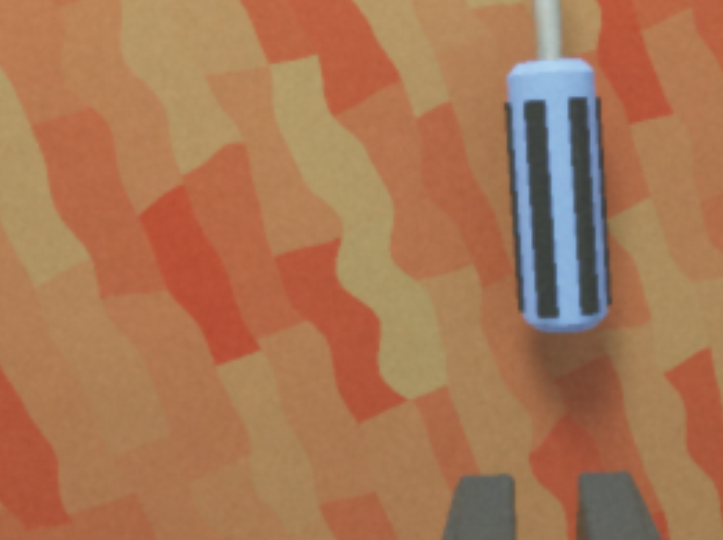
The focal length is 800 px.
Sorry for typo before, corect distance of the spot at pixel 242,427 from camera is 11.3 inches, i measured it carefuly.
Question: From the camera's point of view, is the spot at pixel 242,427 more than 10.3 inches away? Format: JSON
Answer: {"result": true}

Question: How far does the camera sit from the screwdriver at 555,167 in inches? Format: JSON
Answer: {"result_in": 9.5}

